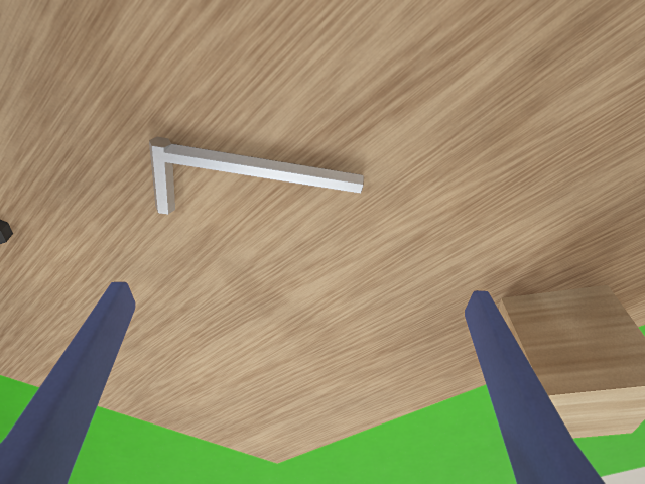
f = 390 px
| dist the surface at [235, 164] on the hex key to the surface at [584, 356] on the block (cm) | 15.6 |
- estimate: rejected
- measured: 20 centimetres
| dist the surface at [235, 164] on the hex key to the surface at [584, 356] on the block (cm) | 20 |
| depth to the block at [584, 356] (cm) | 20.6 |
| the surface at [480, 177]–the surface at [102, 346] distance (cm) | 16.7 |
